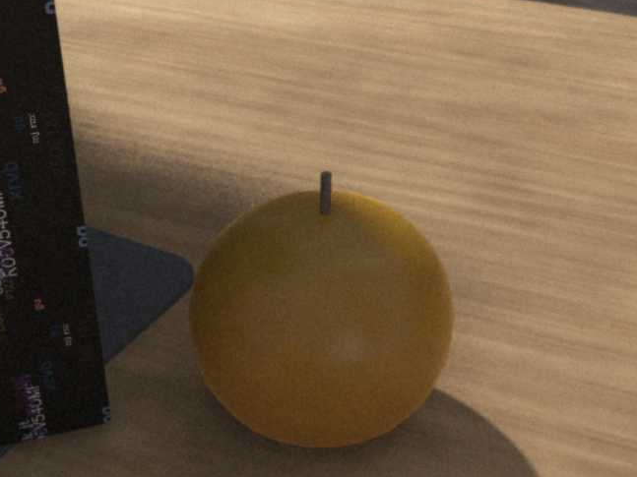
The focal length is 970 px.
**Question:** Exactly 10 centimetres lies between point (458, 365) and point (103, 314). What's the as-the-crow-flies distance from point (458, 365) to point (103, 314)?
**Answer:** 10 centimetres

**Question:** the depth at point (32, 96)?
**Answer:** 18.8 centimetres

